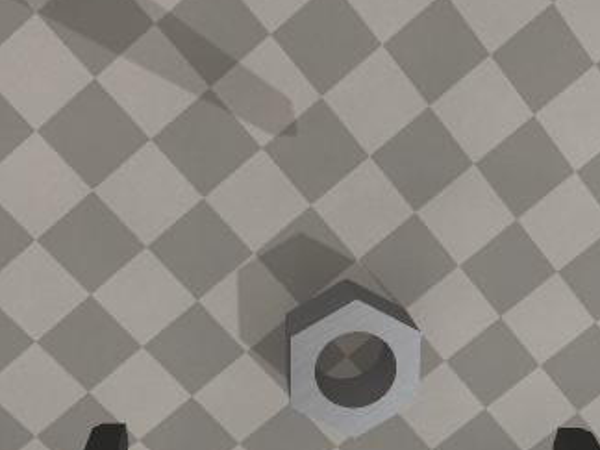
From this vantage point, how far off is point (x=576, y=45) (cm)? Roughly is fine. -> Approx. 15 cm
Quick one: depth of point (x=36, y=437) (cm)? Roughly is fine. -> Approx. 16 cm
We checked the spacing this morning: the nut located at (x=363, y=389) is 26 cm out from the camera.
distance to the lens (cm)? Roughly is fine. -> 26 cm
